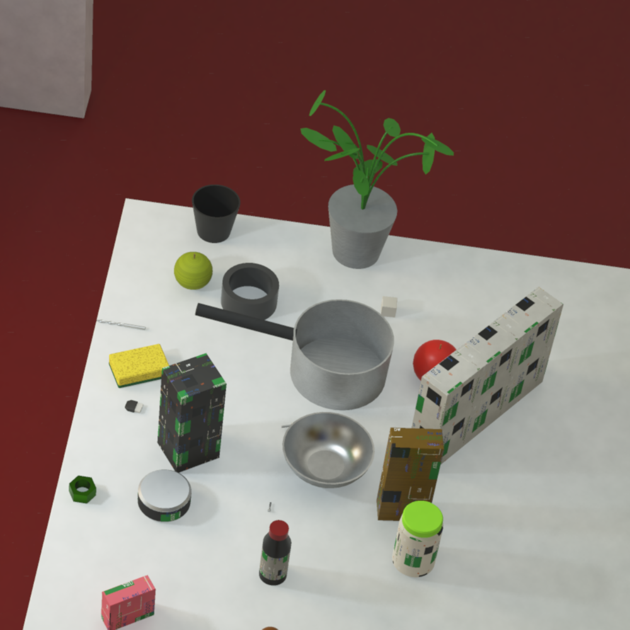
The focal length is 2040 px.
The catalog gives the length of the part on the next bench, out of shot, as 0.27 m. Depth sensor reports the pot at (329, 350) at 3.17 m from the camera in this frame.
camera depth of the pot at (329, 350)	3.17 m
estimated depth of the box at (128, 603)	2.76 m
